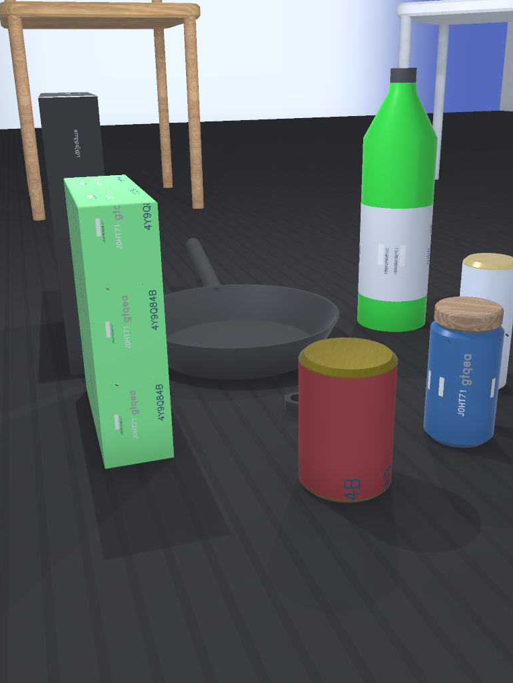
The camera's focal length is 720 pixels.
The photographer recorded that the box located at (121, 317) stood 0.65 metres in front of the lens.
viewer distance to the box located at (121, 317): 0.65 metres
